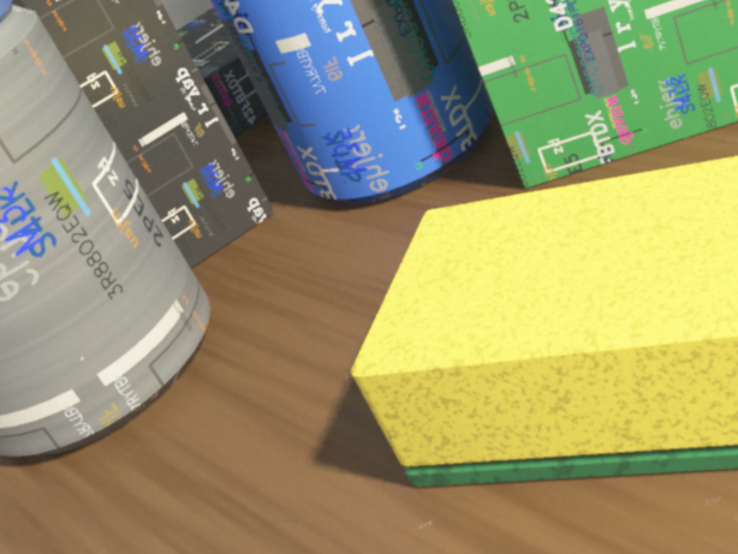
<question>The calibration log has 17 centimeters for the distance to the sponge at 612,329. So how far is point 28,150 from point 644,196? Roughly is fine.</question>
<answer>13 centimeters.</answer>
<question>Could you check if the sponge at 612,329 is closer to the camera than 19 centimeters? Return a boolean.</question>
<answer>True</answer>
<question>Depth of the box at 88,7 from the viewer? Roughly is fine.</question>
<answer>28 centimeters.</answer>
